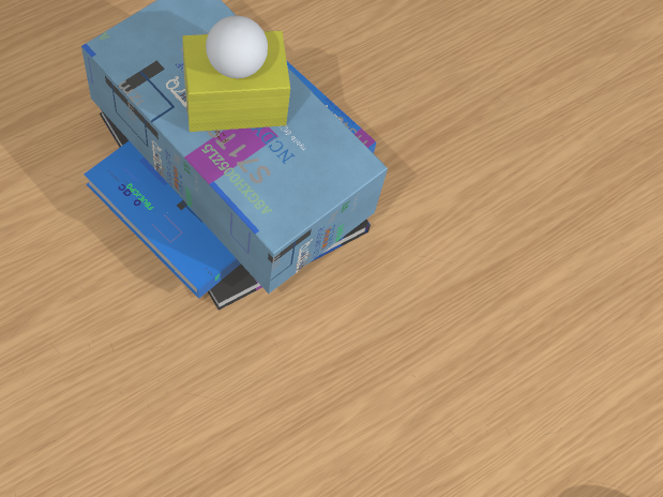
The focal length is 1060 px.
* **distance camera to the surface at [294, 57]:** 96 cm
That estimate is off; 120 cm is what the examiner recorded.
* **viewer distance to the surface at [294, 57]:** 120 cm
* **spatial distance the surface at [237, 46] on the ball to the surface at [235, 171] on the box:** 13 cm
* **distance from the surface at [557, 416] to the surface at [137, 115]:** 50 cm
